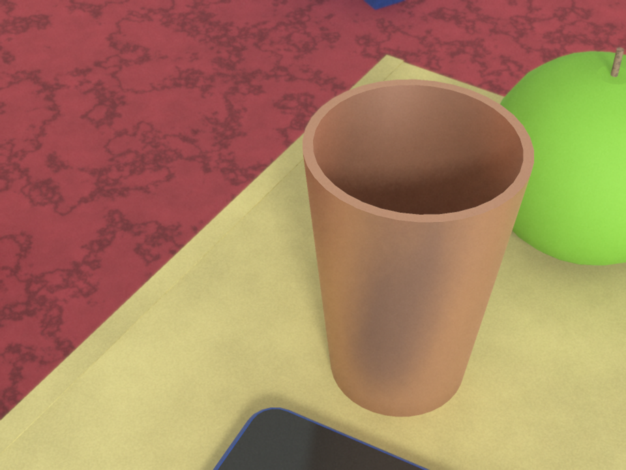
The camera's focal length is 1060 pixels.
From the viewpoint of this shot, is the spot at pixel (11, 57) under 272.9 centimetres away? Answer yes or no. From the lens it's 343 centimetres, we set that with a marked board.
no
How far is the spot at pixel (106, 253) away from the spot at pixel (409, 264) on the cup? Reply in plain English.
Measured in 3D, the distance from the spot at pixel (409, 264) on the cup to the spot at pixel (106, 253) is 243.2 centimetres.
